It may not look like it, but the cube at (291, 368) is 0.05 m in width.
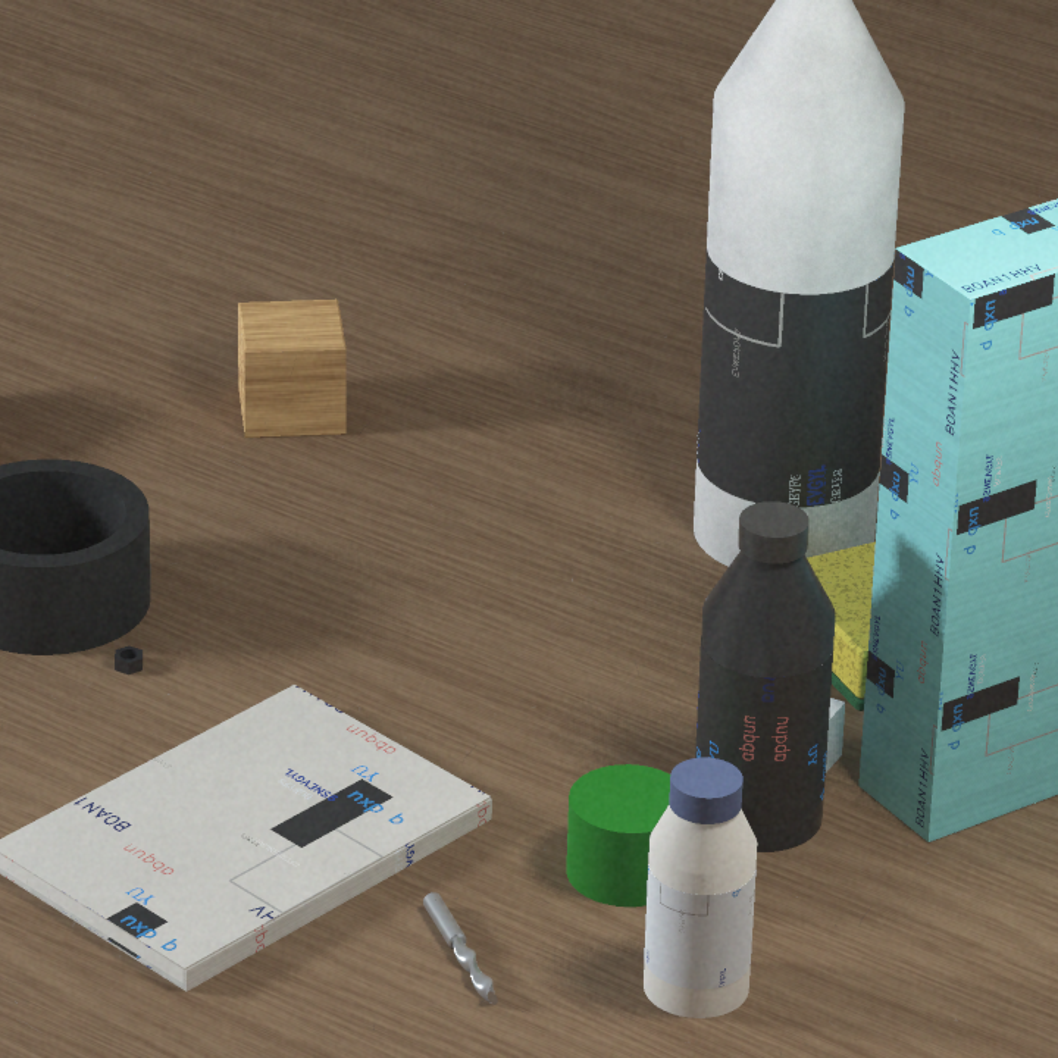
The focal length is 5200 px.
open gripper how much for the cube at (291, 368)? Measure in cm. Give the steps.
Real size ≈ 5.0 cm (given)
Answer: 5.0 cm
